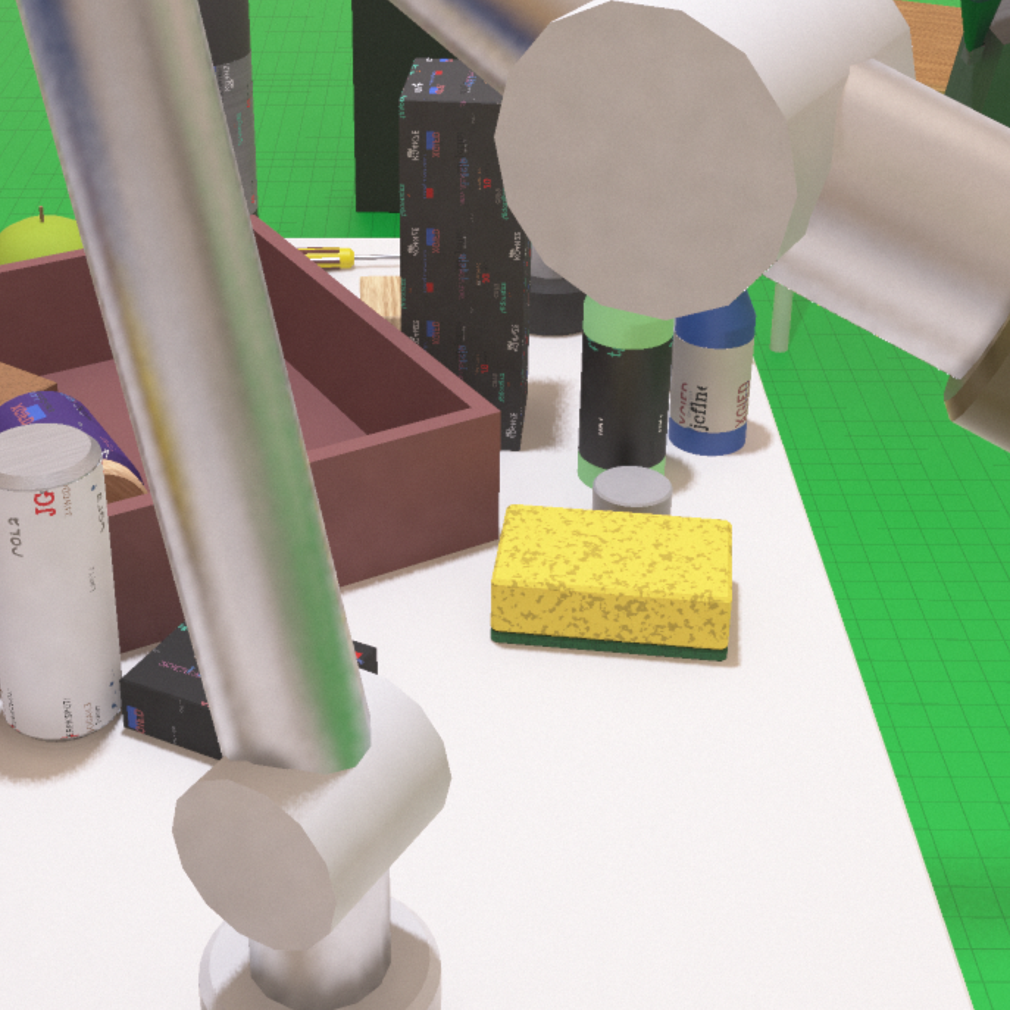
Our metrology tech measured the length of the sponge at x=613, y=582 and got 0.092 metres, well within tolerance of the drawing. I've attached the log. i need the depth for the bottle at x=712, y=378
0.848 metres

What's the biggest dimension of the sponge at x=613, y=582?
0.092 metres

